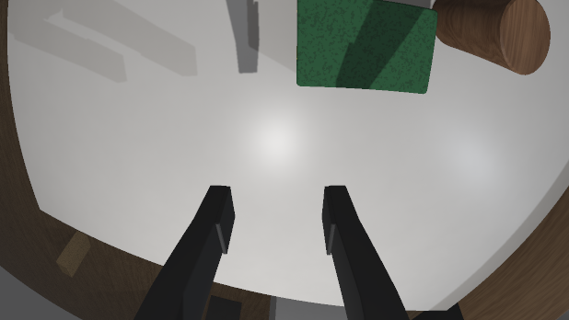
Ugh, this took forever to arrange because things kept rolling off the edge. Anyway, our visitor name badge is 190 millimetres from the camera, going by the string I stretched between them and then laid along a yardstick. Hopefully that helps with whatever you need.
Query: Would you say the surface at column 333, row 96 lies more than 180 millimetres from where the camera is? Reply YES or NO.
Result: YES.
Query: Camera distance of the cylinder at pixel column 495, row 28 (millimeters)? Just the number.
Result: 98
